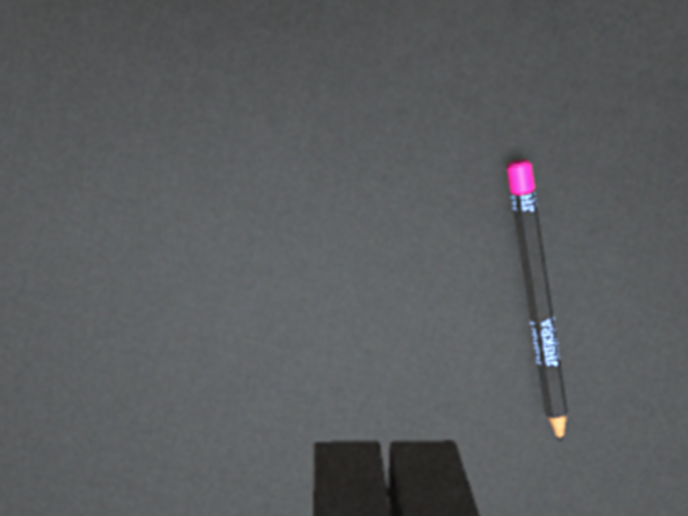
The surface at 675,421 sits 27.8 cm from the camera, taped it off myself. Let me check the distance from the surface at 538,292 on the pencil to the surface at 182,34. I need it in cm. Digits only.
11.3
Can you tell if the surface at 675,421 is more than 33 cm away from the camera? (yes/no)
no
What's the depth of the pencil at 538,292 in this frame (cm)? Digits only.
25.9
